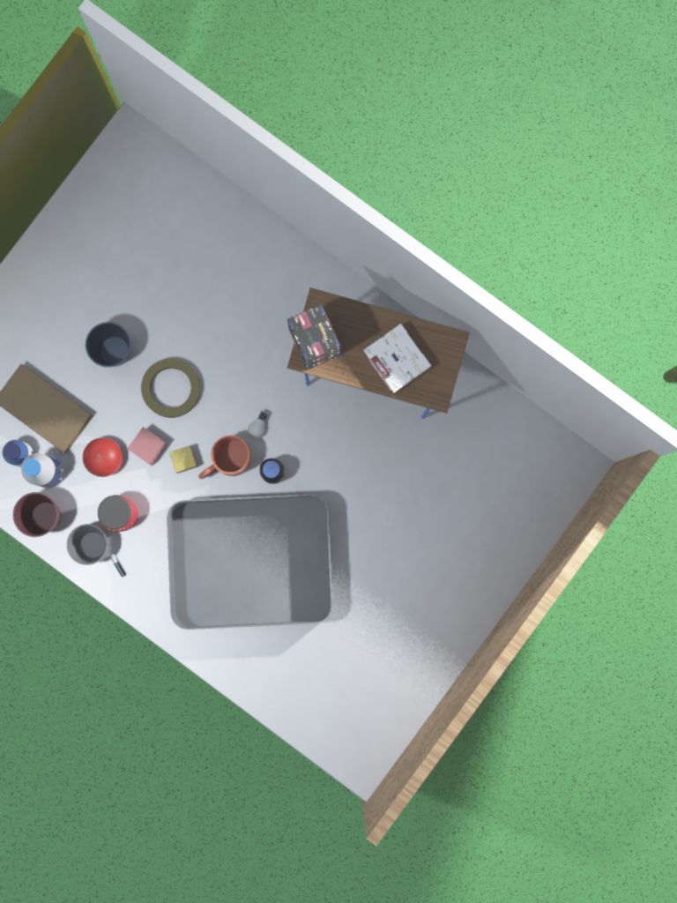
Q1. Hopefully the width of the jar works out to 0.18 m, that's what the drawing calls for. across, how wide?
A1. 0.07 m

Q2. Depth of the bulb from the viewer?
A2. 2.99 m

